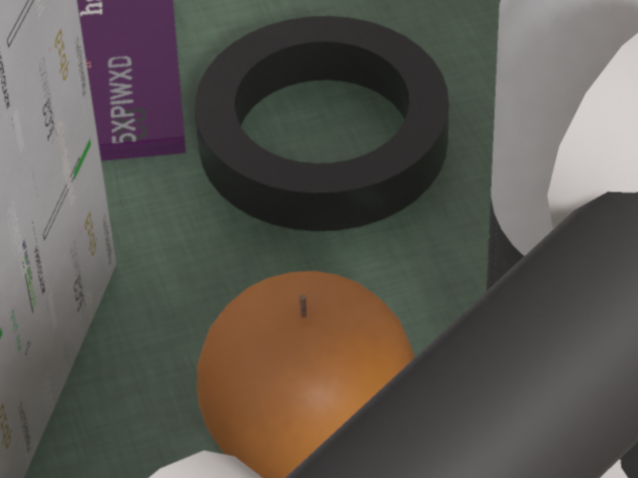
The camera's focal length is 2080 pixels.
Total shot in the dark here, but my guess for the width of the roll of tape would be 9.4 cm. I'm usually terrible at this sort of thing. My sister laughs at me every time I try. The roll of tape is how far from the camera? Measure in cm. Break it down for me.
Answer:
True size ≈ 10.8 cm
Opposite edges: (196, 124), (447, 124)
Size in the image = 447 - 196 = 251 px
Distance from the camera = focal length * true size / size in the image = 2080 * 10.8 / 251 = 89.5 cm
